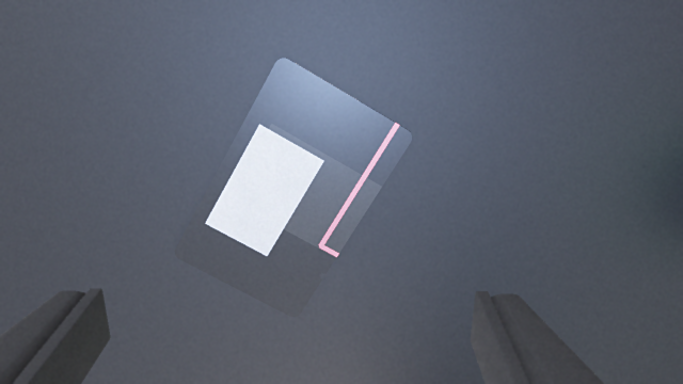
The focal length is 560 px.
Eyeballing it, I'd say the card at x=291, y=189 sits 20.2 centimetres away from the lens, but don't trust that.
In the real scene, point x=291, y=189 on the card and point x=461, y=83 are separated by 7 centimetres, point to point.
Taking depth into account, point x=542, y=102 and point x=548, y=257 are 5.9 centimetres apart.
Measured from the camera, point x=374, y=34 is 18.6 centimetres away.
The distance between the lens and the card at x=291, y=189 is 20.3 centimetres.
